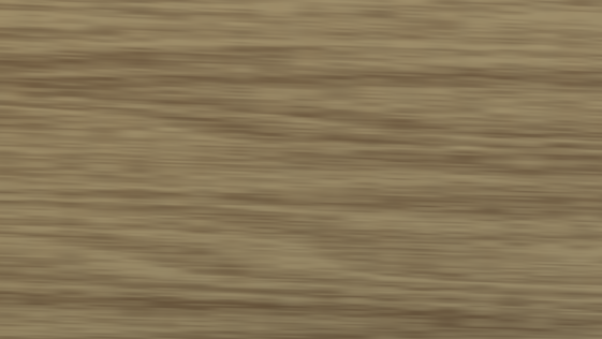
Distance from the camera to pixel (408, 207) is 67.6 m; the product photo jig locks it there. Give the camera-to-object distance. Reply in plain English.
It looks closer to 67.6 cm, so I'd double-check that 67.6 m.
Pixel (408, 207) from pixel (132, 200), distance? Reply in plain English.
Around 10.8 cm, point to point.
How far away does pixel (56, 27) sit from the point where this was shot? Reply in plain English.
It's 63.9 cm away.
